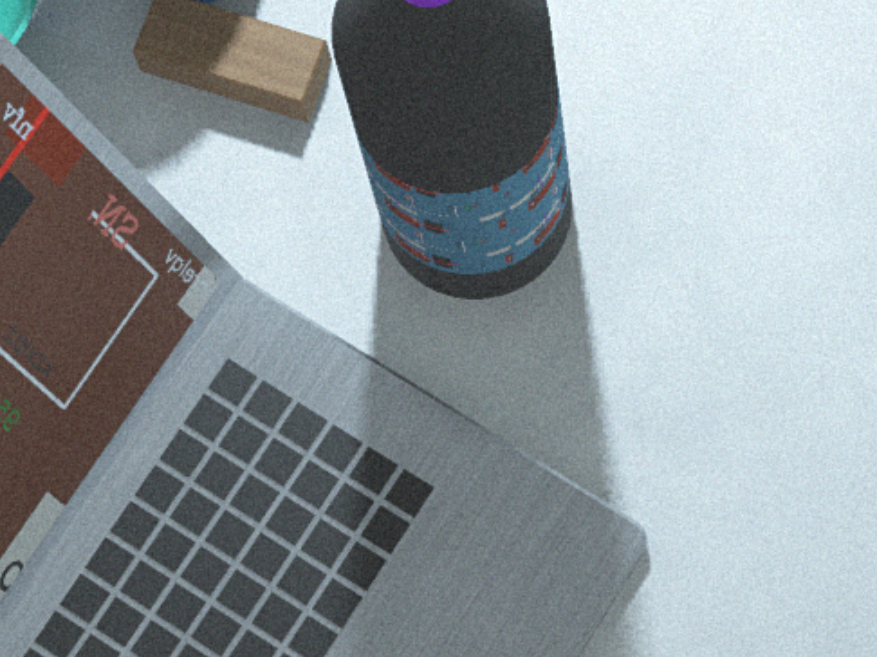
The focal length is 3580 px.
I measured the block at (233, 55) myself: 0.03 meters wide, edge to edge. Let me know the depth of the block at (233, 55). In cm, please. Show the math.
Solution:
Actual size: about 3.0 cm, as given
Endpoints: (220, 93), (244, 16)
Size in the image = sqrt((244 - 220)^2 + (93 - 16)^2) = 81 px
Distance = focal length * actual size / size in the image = 3580 * 3.0 / 81 = 132.6 cm
